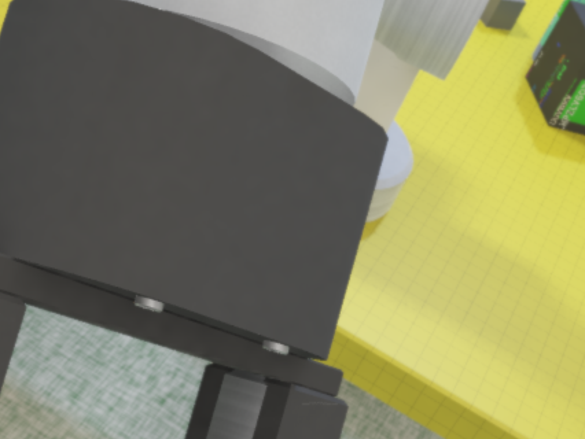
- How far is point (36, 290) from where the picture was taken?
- 206 mm
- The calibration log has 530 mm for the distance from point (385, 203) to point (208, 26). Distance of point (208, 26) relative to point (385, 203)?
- 530 mm
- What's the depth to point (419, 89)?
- 876 mm
